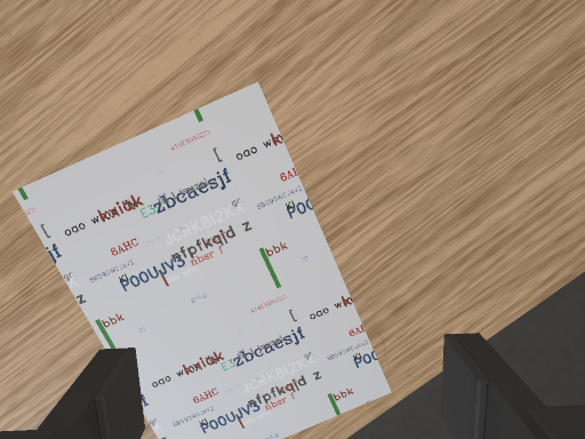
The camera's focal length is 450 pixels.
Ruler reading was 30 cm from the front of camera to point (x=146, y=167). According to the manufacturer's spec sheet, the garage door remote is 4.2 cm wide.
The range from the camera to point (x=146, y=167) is 30 cm.
